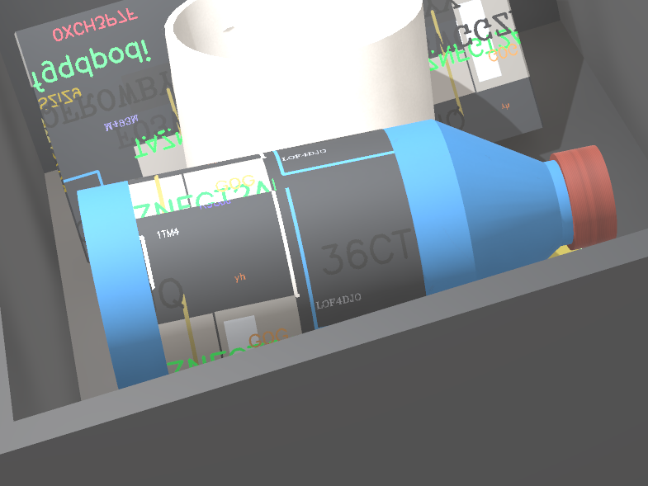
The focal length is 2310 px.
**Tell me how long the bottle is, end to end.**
155 millimetres

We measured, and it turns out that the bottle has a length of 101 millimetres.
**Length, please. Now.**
101 millimetres

